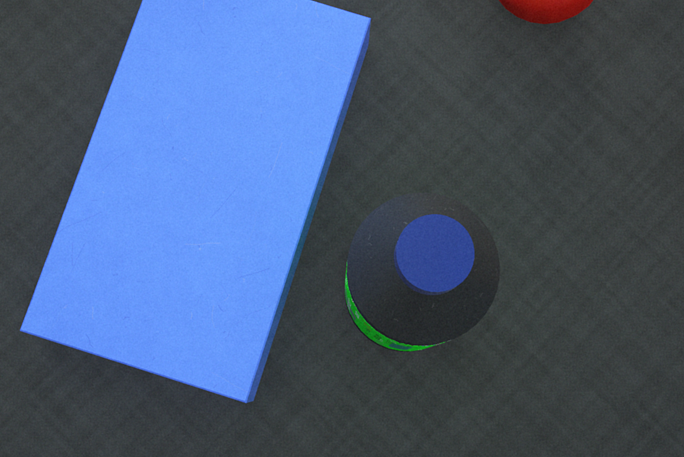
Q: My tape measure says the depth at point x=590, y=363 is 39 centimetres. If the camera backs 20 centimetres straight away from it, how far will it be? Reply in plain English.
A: That comes to 59 centimetres.
